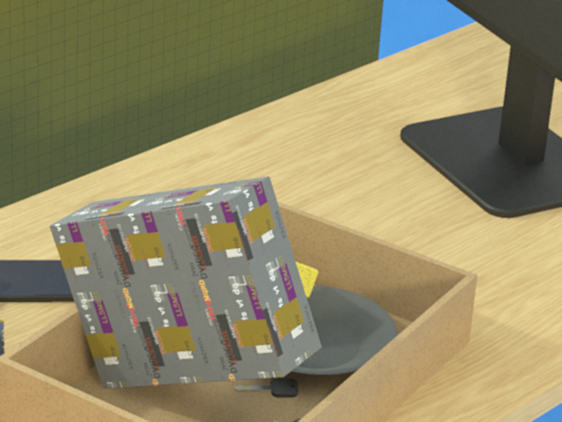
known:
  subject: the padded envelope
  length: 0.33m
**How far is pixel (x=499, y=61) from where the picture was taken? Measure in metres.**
2.39

